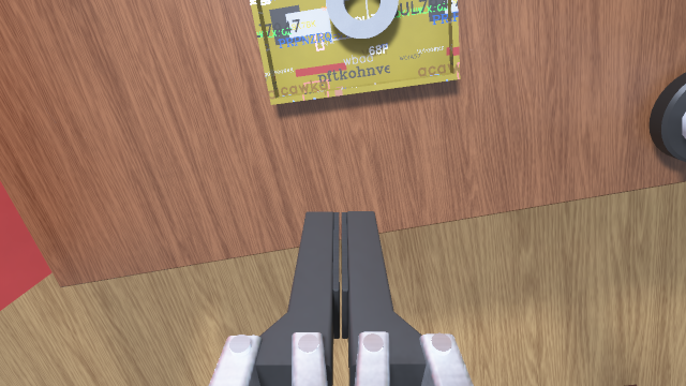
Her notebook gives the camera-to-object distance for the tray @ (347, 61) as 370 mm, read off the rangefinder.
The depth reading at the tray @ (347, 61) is 370 mm.
